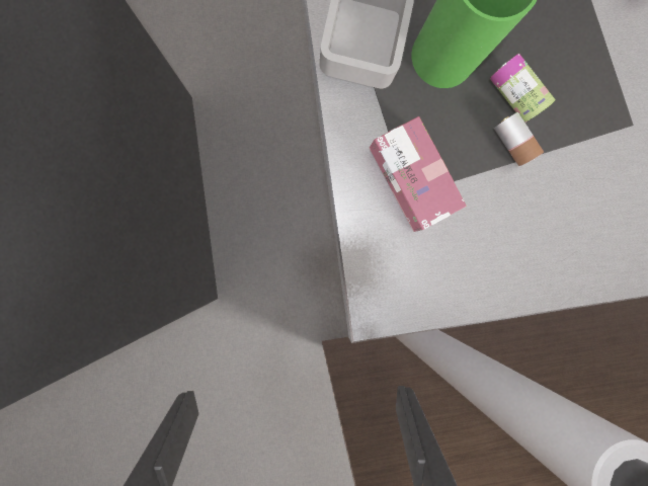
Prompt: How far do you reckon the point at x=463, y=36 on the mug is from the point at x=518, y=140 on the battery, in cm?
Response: It comes to 12.4 cm.

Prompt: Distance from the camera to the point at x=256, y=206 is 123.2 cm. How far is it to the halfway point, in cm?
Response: It works out to 61.6 cm.

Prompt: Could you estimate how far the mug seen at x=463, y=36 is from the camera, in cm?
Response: That's 29.5 cm.

